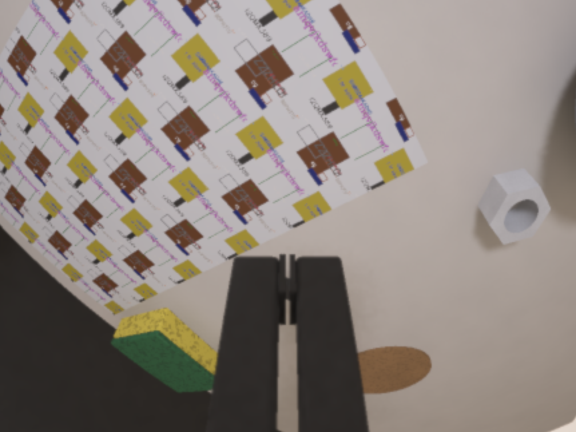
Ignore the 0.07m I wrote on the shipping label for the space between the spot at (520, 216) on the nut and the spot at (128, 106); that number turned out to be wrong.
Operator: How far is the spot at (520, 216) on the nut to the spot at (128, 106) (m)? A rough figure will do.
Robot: ~0.24m
